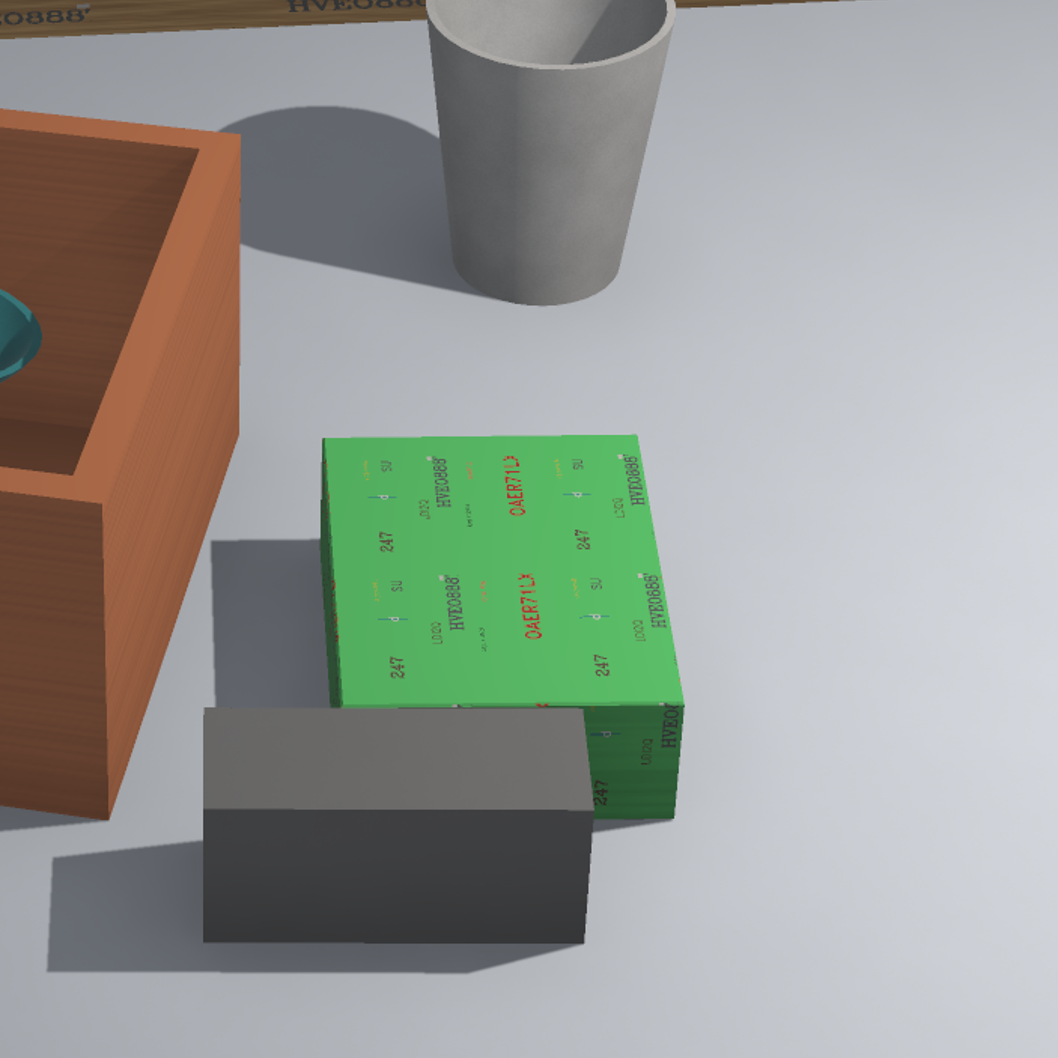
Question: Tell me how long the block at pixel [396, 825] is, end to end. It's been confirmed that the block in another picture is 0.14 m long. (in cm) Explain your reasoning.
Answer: Depth ≈ 112.9 cm
Edge pixels: (203, 825), (592, 825)
Size in pixels = 592 − 203 = 389 px
Focal length ≈ 3990 px
True size = depth × size in pixels ÷ focal length = 112.9 × 389 ÷ 3990 = 11.0 cm
